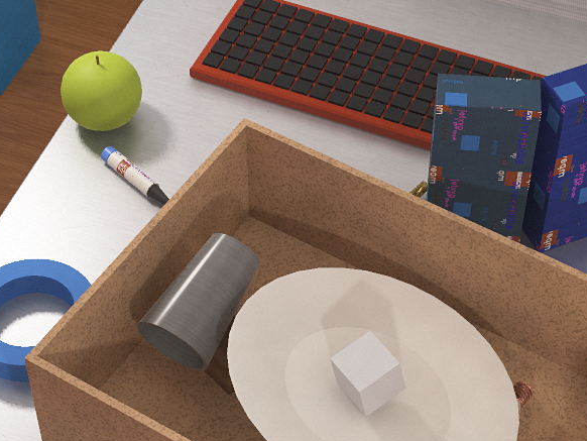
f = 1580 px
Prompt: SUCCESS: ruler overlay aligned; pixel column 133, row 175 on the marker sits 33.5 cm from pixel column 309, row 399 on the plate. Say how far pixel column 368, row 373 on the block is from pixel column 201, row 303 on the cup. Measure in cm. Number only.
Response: 14.9

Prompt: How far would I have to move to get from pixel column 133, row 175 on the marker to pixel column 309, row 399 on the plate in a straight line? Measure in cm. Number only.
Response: 33.5

